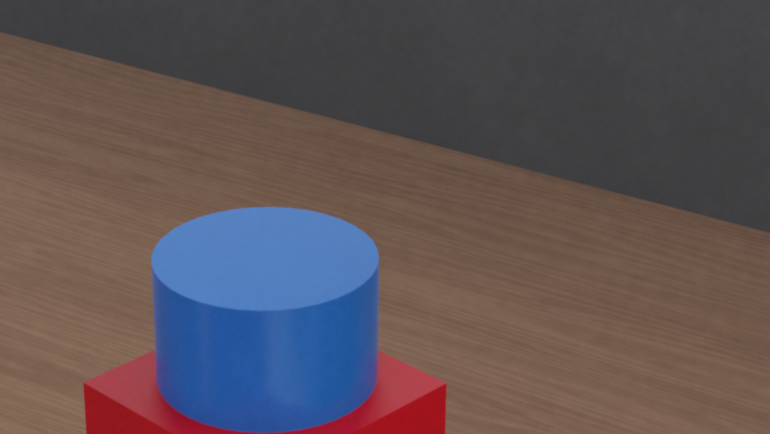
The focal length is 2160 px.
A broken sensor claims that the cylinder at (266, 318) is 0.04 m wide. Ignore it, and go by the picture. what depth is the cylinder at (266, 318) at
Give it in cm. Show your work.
True size ~ 4.0 cm
Endpoints: (154, 319), (377, 319)
Size in pixels = 377 - 154 = 223 px
Distance from the camera = focal length * true size / size in pixels = 2160 * 4.0 / 223 = 38.7 cm
